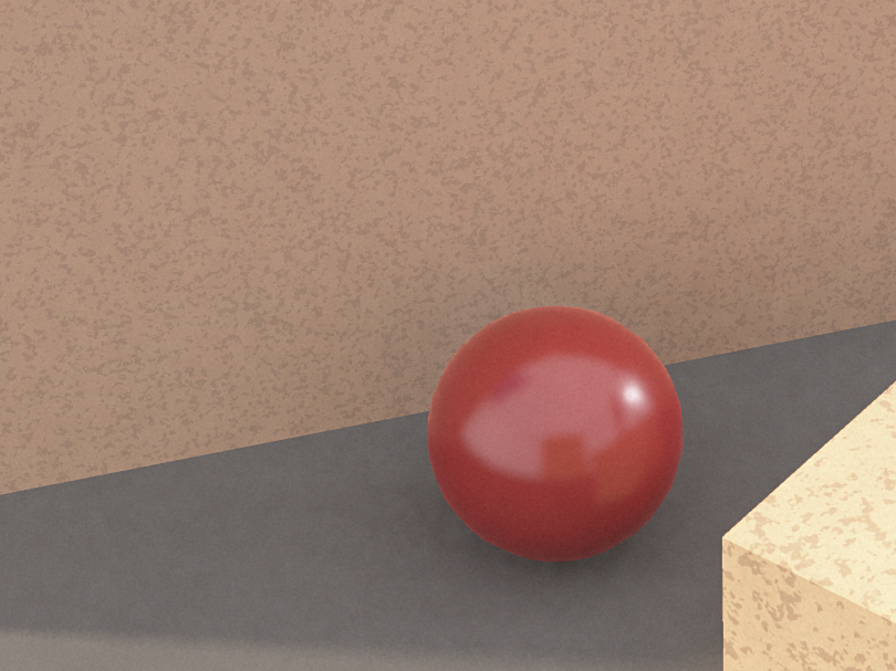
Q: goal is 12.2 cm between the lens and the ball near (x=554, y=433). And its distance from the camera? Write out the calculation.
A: Actual span ≈ 4.2 cm
Endpoints: (427, 433), (681, 433)
Span in pixels = 681 − 427 = 254 px
Focal length ≈ 2500 px
Distance = focal length × actual span ÷ span in pixels = 2500 × 4.2 ÷ 254 = 41.3 cm
